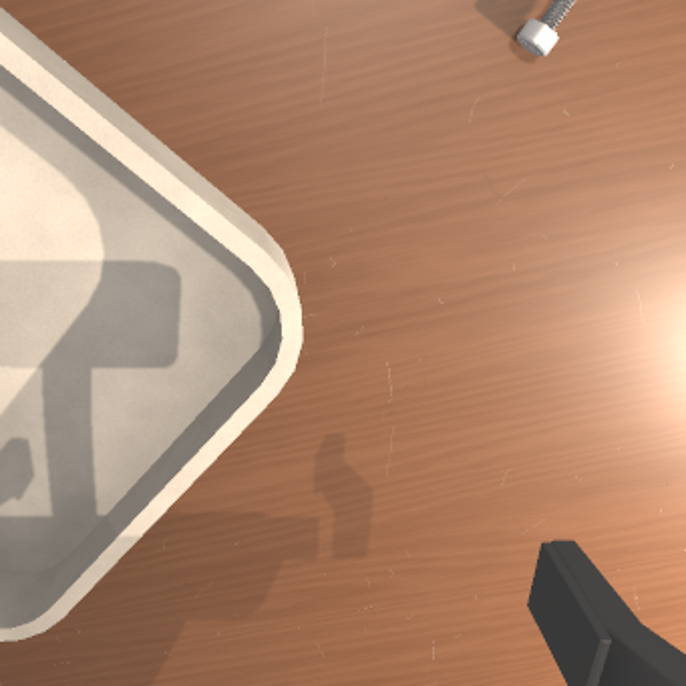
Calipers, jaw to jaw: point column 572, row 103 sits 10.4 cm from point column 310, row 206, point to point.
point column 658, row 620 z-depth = 36.9 cm
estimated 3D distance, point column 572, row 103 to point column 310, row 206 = 10.4 cm
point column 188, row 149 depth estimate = 23.7 cm
